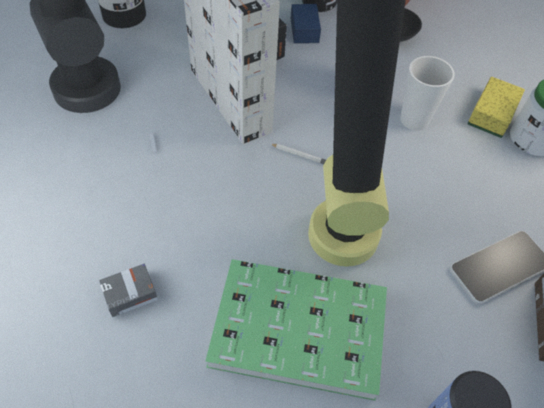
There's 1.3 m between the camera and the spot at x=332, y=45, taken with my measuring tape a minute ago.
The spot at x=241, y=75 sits 0.97 m from the camera.
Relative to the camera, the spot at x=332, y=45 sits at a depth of 1.3 m.
